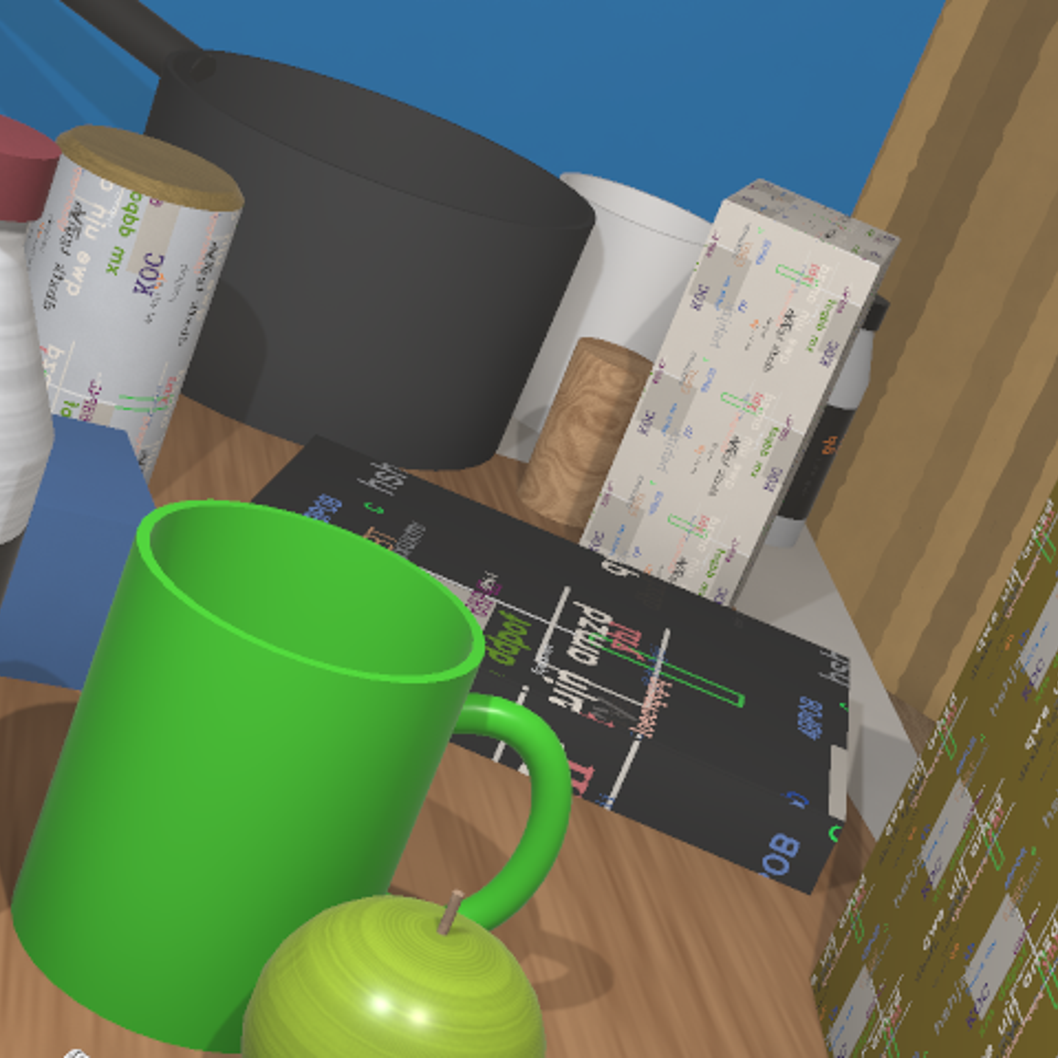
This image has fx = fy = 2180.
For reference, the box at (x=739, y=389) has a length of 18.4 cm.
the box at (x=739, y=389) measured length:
18.4 cm
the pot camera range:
100.2 cm
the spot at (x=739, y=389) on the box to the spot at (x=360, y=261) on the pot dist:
18.7 cm
